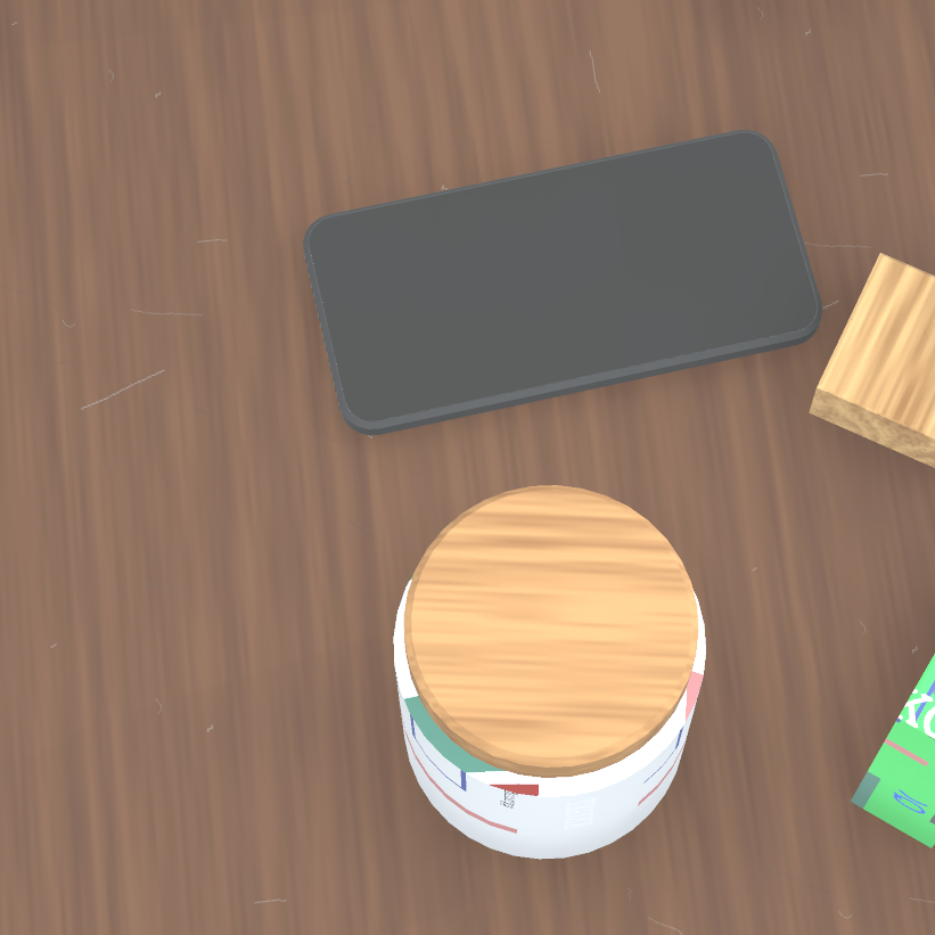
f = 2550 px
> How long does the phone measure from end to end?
The true length of the phone, not its pixel size, is 14.9 centimetres.
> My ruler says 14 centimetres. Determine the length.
The longest visible dimension of the phone is 14 centimetres.
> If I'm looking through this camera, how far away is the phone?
Along the camera's viewing axis, the phone is 72.9 centimetres out.
